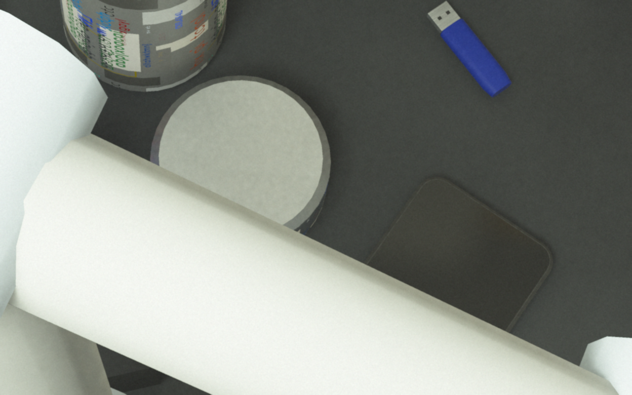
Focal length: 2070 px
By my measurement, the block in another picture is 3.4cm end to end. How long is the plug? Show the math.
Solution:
Depth ≈ 102.6 cm
Edge pixels: (435, 7), (502, 91)
Apparent size = √((502 - 435)² + (91 - 7)²) = 107 px
Actual size = depth · apparent size / focal length = 102.6 · 107 / 2070 = 5.3 cm
